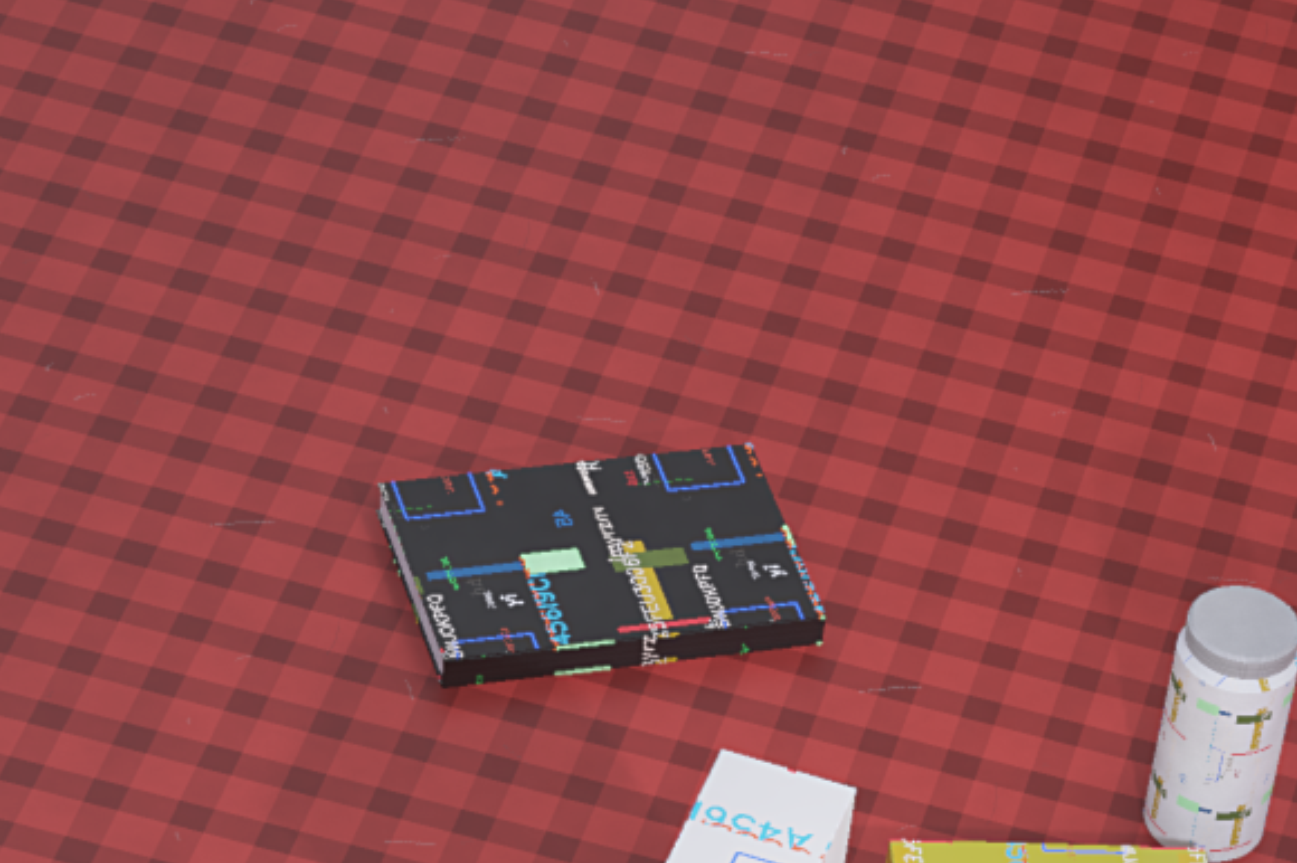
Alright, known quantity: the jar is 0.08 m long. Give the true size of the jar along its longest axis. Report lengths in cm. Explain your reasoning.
Real size = 8.0 cm (as stated)
There's nothing to calculate: the length is 8.0 cm.
